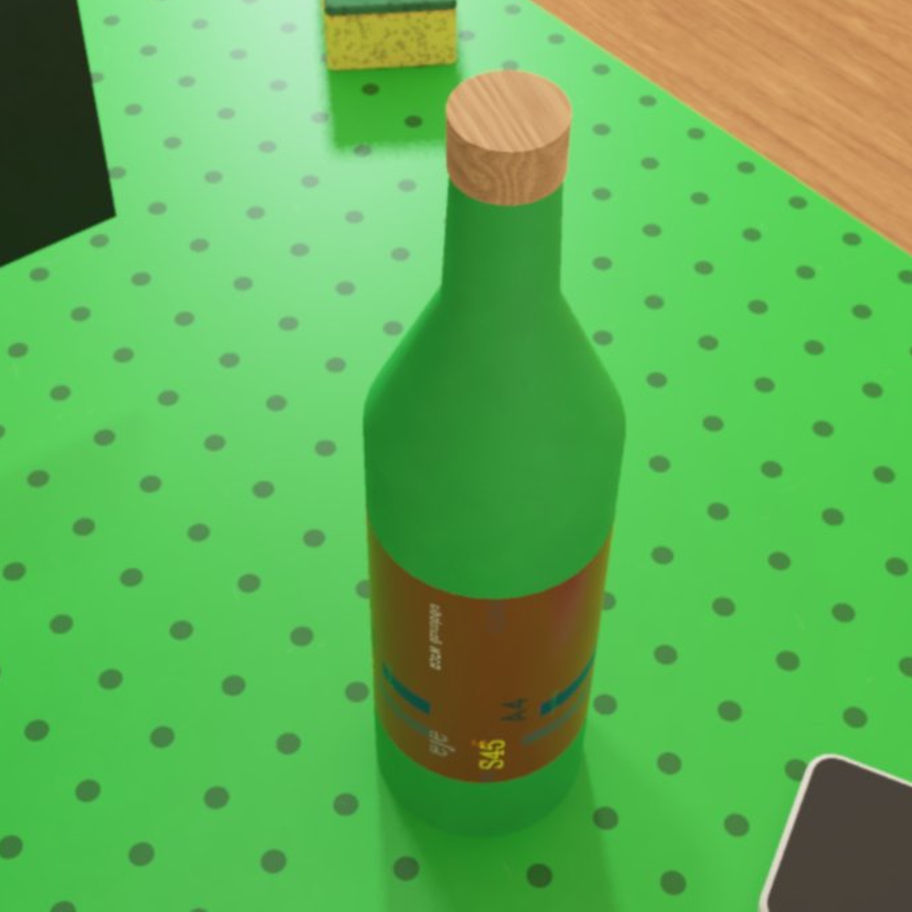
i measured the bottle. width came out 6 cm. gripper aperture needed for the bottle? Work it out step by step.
True span = 6.0 cm (given)
No estimate is needed, so the answer is 6.0 cm.
